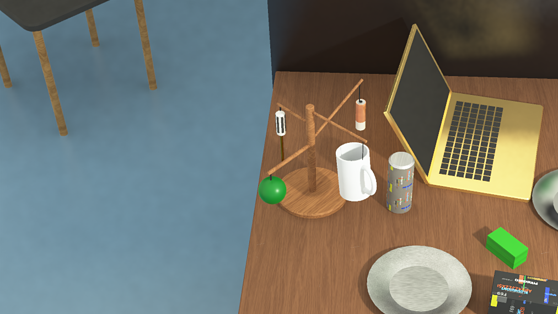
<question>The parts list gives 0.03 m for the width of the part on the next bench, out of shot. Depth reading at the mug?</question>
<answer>Measured from the camera, the mug is 1.83 m away.</answer>
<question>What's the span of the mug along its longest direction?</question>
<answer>The span of the mug along its longest direction is 0.12 m.</answer>
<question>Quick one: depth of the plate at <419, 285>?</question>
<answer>Seen from the camera, the plate at <419, 285> lies at a depth of 1.83 m.</answer>
